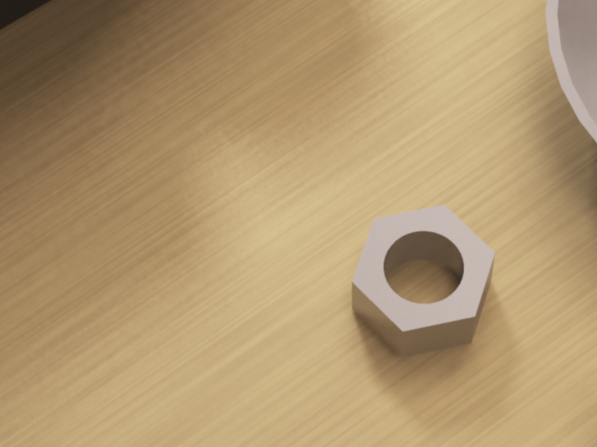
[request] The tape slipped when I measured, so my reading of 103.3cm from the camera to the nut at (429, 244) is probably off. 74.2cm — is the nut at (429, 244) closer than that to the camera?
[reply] Yes.
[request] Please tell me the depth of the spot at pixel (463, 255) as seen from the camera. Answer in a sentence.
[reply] Seen from the camera, the spot at pixel (463, 255) lies at a depth of 59.4cm.
